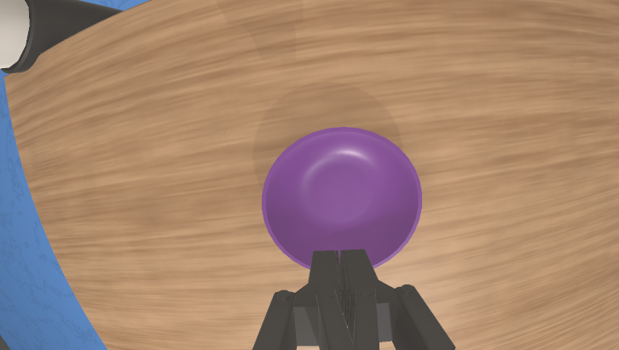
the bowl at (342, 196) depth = 10 inches
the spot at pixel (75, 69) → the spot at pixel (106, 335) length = 13 inches
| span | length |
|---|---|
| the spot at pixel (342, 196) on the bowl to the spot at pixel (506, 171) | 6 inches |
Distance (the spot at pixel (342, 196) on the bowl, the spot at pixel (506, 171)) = 6 inches
